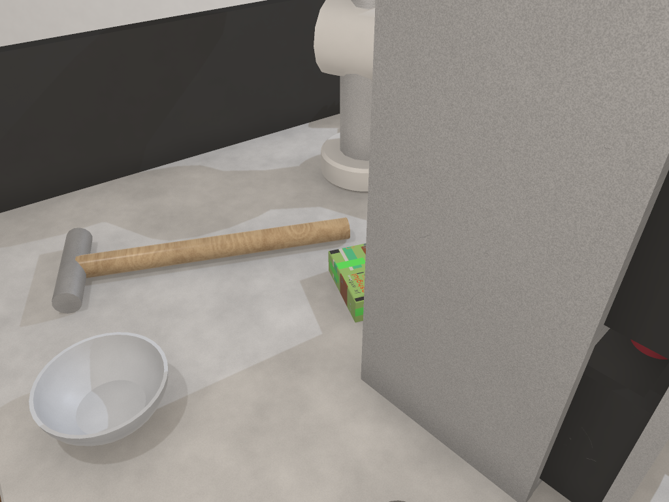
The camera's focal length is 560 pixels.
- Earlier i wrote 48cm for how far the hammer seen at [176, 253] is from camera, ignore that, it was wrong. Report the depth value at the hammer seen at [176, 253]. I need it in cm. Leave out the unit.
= 59.4
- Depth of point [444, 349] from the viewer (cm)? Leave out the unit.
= 38.4
